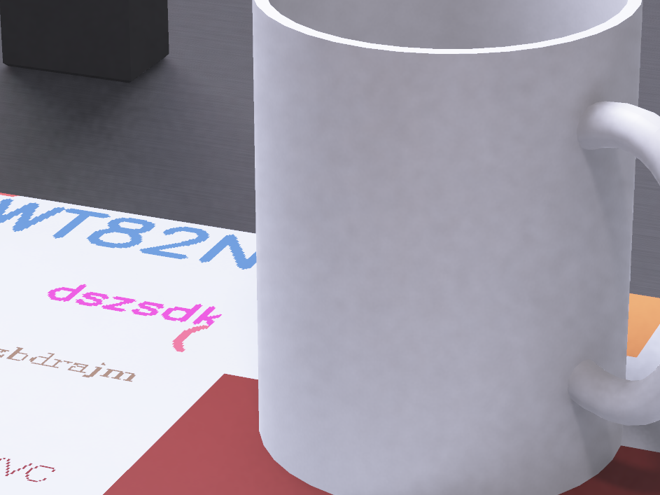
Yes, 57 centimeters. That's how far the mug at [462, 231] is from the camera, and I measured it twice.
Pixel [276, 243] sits 59.7 centimeters from the camera.
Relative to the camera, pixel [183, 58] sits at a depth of 274.1 centimeters.
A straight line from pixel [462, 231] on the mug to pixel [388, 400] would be 4.5 centimeters long.
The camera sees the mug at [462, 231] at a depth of 57 centimeters.
